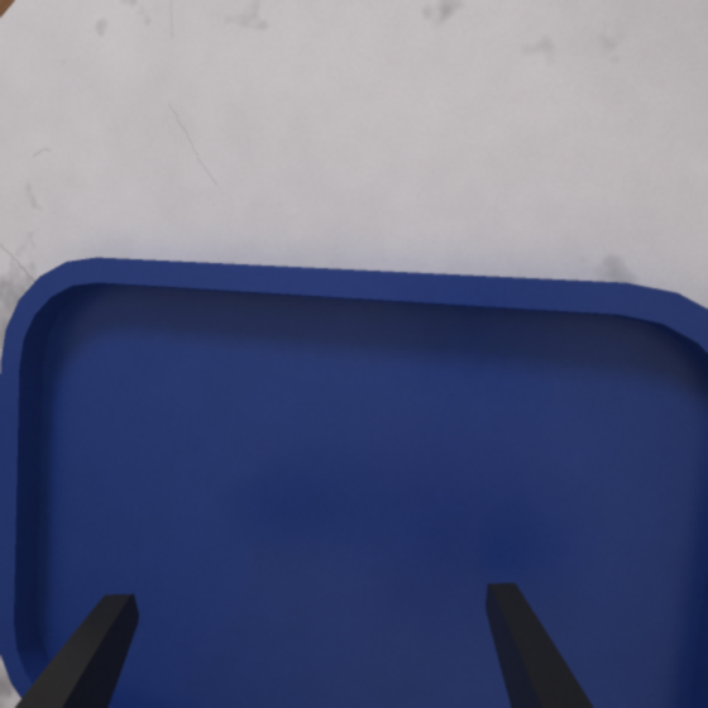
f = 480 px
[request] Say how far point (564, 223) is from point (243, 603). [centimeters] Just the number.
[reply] 14.8
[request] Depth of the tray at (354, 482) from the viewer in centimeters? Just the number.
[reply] 14.2
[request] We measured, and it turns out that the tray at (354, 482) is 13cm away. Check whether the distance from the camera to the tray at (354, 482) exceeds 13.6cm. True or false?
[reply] False
